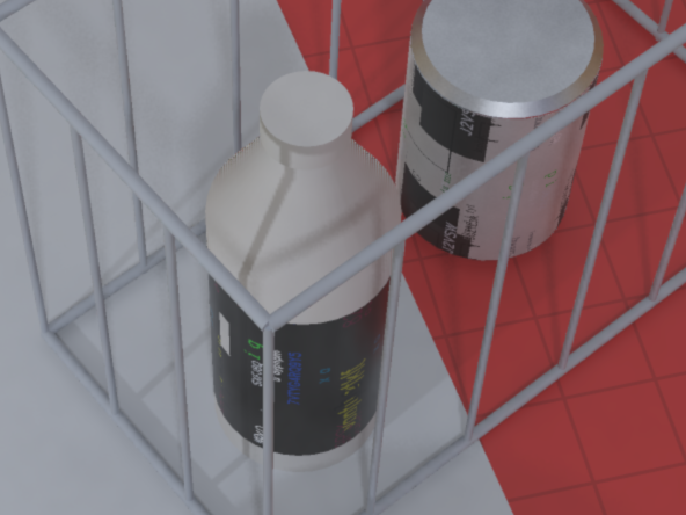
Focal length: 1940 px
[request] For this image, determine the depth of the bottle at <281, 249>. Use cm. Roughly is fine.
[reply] 65
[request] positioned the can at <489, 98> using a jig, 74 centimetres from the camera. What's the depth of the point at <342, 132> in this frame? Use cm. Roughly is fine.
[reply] 62
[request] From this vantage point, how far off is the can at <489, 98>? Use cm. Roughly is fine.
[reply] 74
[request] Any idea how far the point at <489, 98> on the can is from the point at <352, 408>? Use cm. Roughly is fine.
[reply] 13
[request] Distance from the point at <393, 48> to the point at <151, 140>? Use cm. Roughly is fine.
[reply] 12
